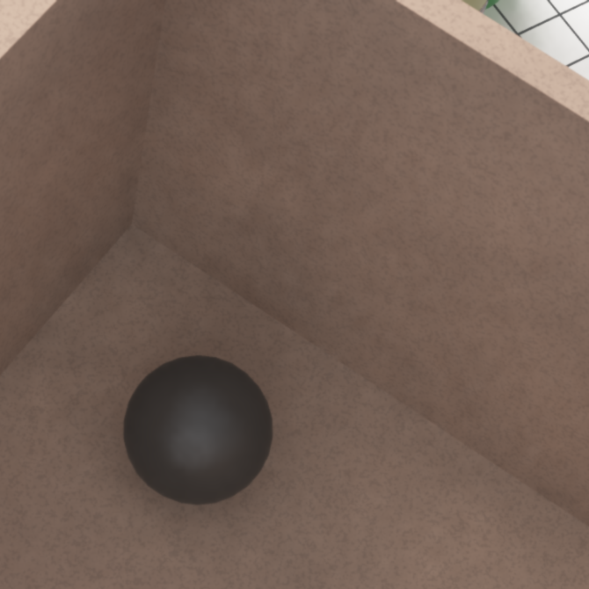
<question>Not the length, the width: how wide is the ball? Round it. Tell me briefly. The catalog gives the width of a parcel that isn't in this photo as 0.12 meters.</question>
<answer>The ball measures 0.04 meters across.</answer>
